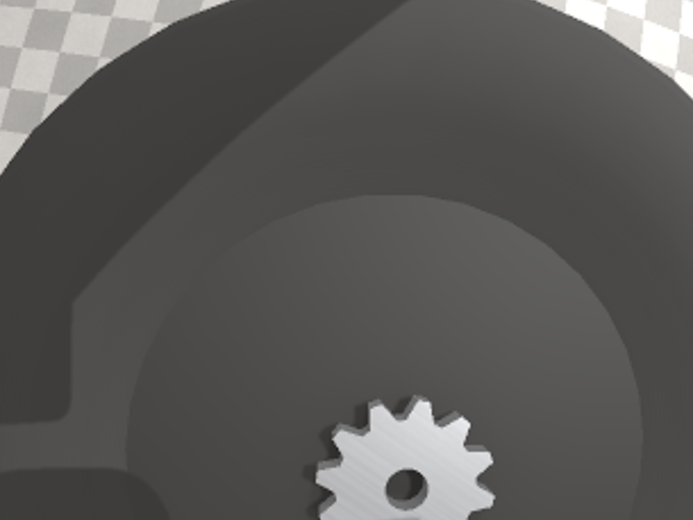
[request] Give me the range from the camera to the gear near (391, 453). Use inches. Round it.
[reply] Looks like 7 inches.
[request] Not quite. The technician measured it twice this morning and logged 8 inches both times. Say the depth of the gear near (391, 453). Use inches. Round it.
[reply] You said it's 8 inches.
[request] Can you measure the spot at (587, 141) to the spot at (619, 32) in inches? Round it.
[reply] I get 2 inches.
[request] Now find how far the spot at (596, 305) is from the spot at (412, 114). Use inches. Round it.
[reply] I get 3 inches.
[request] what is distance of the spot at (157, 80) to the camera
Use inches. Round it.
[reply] The camera is 8 inches from the spot at (157, 80).
